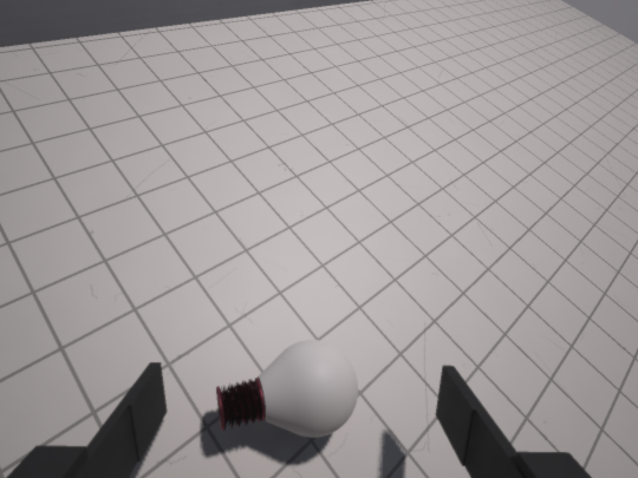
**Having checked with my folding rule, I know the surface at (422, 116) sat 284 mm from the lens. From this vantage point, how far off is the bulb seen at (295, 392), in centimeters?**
10.6cm

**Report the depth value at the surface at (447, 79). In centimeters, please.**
33.3cm

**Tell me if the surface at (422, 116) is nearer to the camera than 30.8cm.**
yes

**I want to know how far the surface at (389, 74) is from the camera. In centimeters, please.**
31cm

